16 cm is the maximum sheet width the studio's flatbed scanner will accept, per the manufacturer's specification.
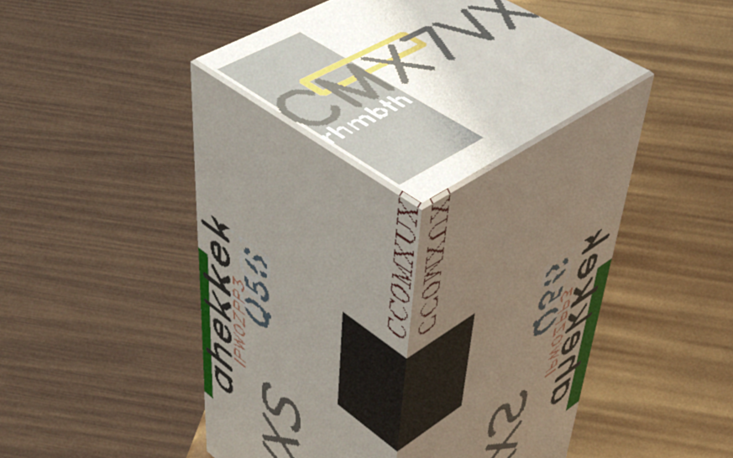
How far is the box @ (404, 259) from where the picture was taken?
Approx. 24.7 cm
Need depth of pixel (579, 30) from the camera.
Approx. 54 cm
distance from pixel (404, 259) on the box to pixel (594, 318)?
Approx. 8.9 cm
